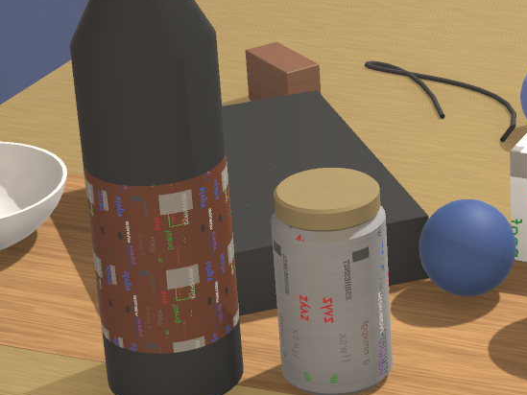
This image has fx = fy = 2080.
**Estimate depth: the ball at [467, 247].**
Its depth is about 139 cm.

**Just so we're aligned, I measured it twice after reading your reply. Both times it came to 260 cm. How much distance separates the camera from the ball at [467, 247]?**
The depth is 260 cm.

